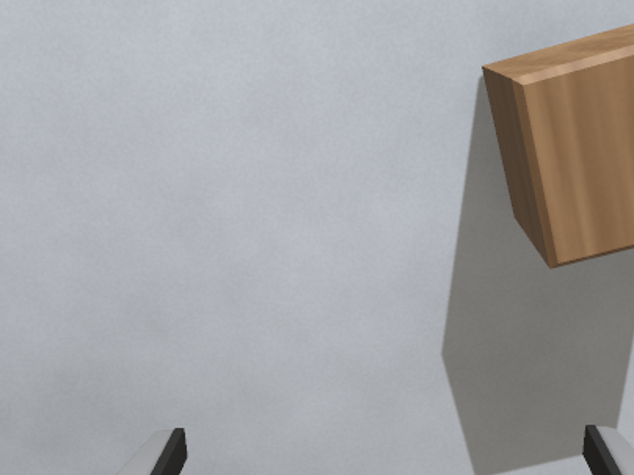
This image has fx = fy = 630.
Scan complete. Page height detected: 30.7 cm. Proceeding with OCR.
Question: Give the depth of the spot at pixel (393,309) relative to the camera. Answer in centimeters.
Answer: ~15.5 centimetres

